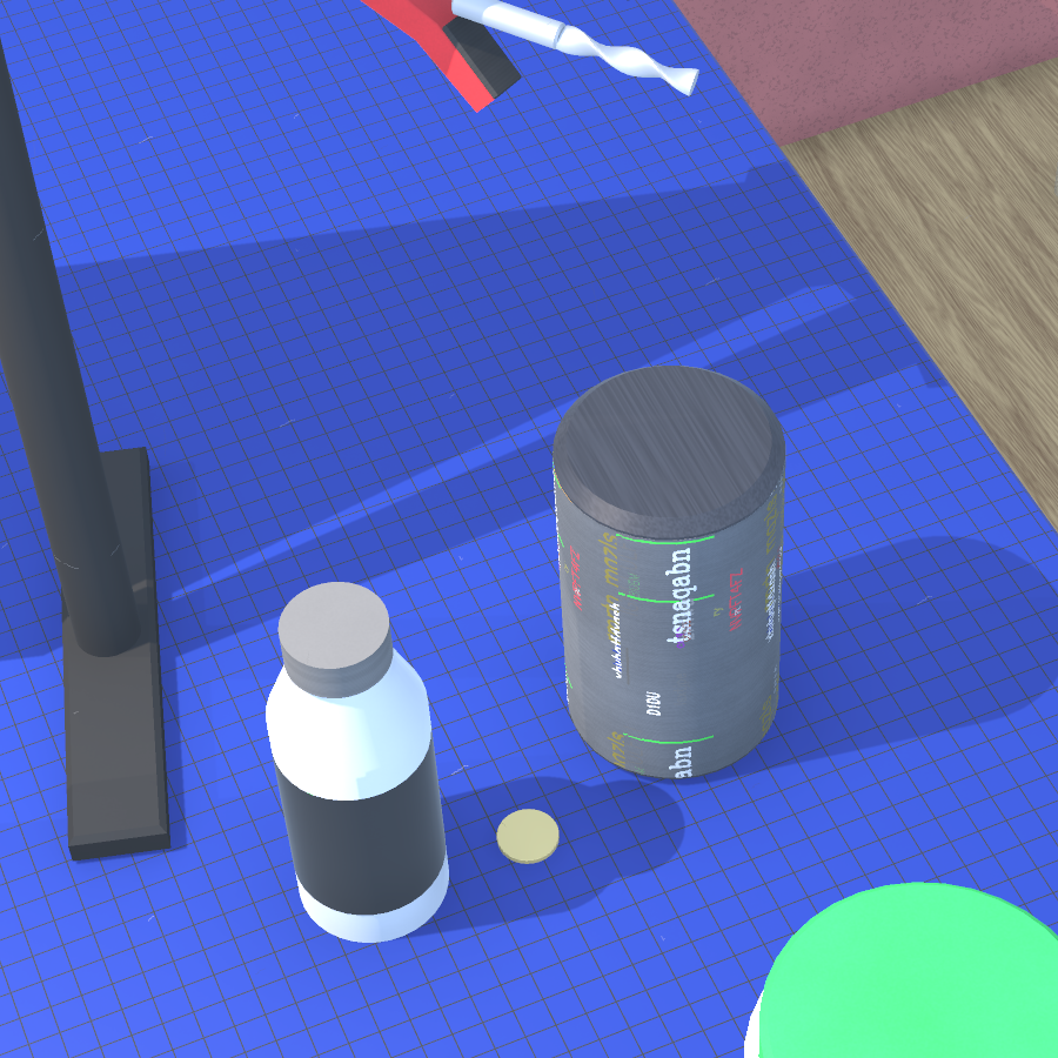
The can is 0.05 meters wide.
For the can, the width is 0.05 meters.
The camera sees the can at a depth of 0.62 meters.
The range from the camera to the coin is 0.68 meters.
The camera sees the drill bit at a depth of 0.61 meters.
